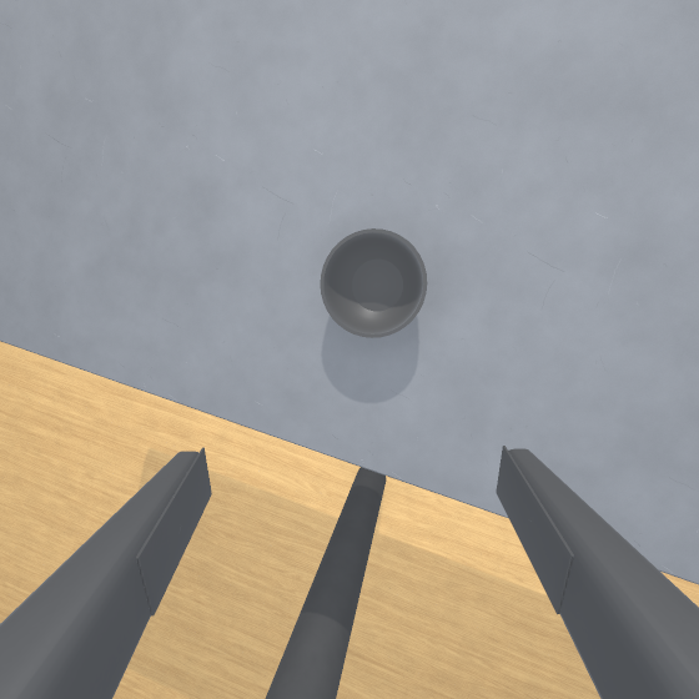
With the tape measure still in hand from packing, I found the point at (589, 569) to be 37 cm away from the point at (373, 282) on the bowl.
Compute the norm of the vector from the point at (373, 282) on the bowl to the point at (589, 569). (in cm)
37 centimeters

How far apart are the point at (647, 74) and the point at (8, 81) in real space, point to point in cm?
approx. 71.8 centimeters

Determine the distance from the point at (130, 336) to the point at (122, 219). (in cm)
approx. 14.5 centimeters

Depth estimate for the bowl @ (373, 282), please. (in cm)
approx. 43.3 centimeters

